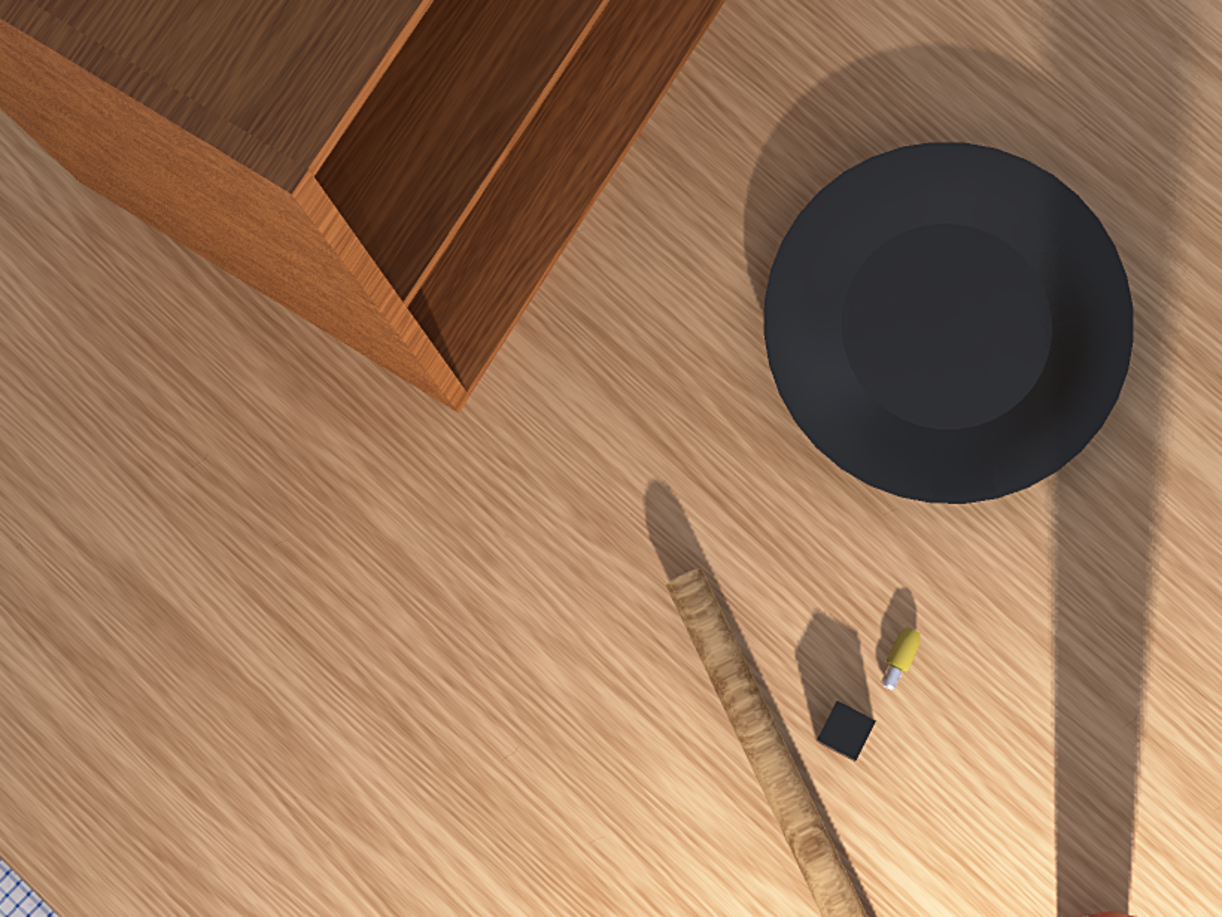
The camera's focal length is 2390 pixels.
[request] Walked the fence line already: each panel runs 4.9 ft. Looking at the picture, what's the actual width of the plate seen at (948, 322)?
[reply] 0.8 ft
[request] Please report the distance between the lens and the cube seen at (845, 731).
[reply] 4.8 ft
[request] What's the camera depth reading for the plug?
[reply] 4.9 ft
